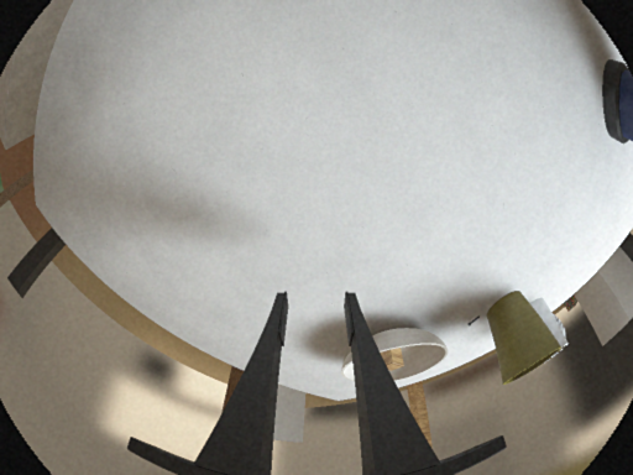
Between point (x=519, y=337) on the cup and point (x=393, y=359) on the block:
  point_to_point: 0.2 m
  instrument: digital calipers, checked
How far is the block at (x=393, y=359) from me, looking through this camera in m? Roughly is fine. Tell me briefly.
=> The camera is 0.29 m from the block at (x=393, y=359).
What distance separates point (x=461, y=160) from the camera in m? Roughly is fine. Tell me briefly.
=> The depth is 0.15 m.
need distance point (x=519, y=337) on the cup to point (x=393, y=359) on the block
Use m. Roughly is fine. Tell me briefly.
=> Straight line: 0.2 m.
